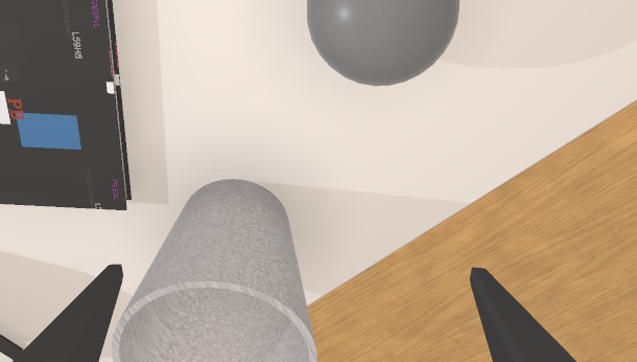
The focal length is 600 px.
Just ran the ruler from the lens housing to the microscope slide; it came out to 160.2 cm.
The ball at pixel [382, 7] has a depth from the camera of 20.1 cm.
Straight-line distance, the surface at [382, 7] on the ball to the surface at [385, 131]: 9.2 cm.
